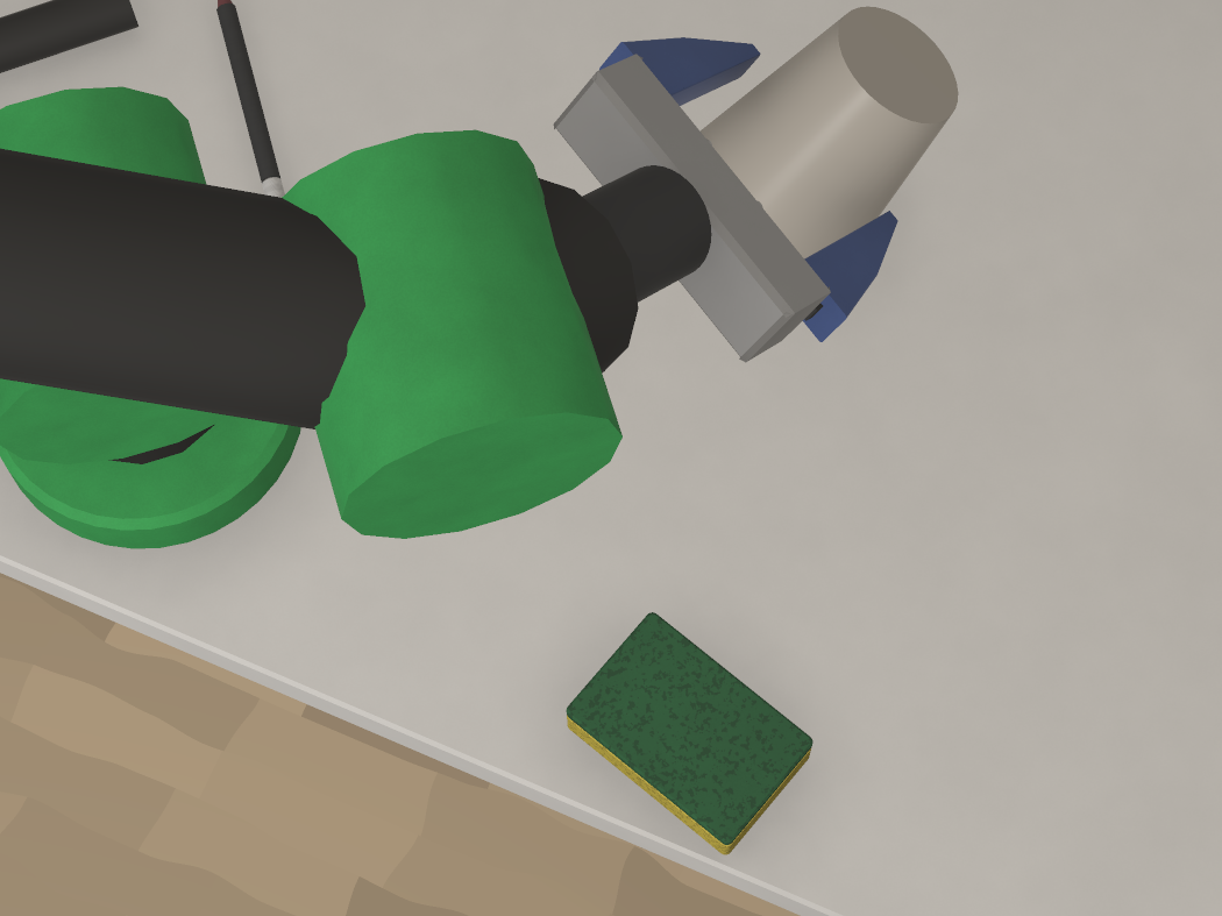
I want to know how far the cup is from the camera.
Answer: 1.2 m.
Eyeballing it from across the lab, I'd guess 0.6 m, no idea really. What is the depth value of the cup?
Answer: 1.2 m.
